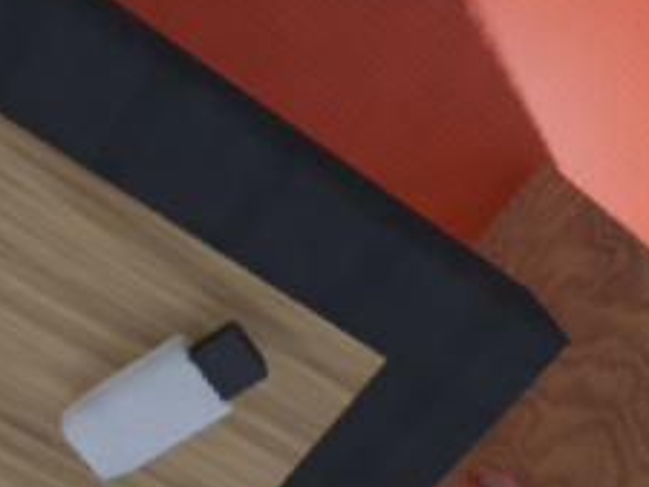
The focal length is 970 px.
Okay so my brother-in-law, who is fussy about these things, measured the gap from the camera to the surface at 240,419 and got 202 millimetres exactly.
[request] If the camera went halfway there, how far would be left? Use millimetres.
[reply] 101 millimetres
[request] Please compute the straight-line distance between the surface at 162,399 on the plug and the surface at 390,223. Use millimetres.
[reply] 56 millimetres
